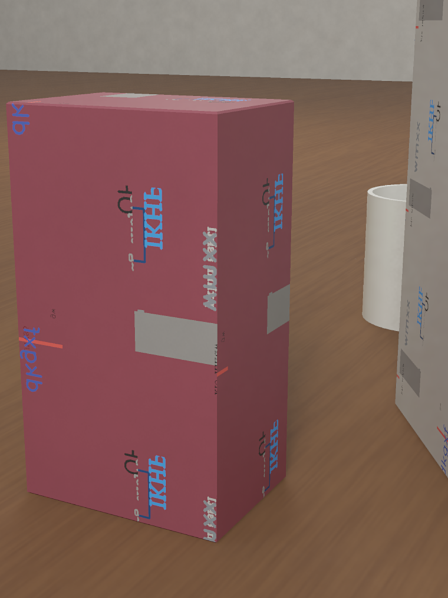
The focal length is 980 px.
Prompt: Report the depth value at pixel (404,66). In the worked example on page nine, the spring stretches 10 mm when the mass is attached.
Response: Roughly 3592 mm.

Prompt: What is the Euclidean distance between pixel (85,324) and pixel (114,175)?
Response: Close to 62 mm.

